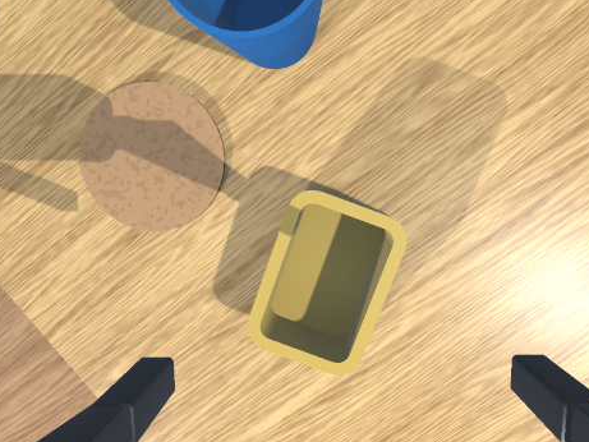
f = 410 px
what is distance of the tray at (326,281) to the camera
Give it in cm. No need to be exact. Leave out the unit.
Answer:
28
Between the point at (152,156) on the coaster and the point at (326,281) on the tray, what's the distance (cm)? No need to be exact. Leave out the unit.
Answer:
14
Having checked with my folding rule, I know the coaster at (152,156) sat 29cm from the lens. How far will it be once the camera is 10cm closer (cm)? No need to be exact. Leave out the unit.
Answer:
19
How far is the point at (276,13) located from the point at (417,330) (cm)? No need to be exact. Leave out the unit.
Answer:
23
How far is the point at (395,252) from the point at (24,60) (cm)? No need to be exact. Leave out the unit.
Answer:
28
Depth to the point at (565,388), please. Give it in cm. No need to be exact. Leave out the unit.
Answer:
10
